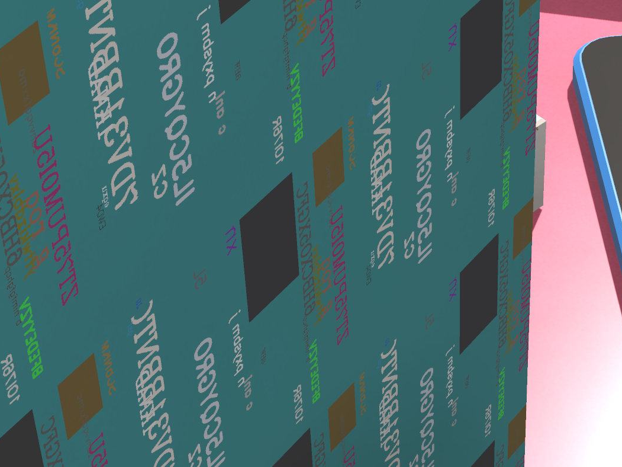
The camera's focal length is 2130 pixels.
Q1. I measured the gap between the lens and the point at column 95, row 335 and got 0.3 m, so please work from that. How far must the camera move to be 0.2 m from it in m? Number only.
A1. 0.1

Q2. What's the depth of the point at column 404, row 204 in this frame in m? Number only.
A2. 0.36

